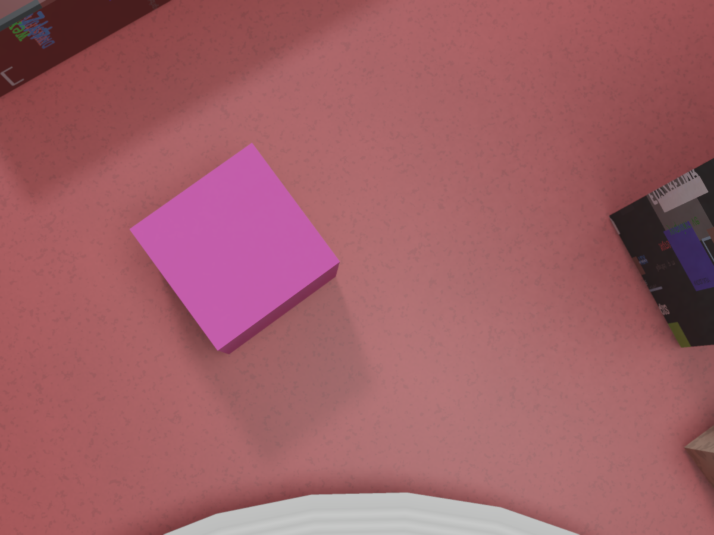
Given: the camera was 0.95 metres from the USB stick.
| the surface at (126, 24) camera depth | 0.27 metres |
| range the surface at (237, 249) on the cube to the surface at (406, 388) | 0.06 metres |
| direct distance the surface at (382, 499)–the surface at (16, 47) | 0.14 metres |
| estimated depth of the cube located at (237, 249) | 0.23 metres |
